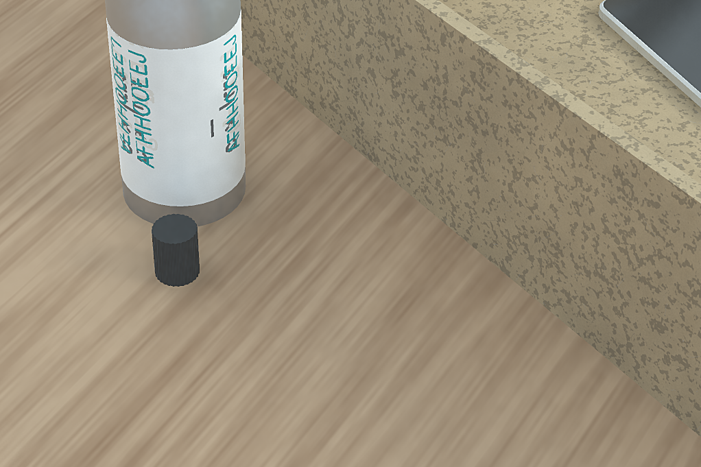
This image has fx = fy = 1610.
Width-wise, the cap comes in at 2.2 cm.
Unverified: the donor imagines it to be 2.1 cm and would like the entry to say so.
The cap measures 2.2 cm across.
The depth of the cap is 79.1 cm.
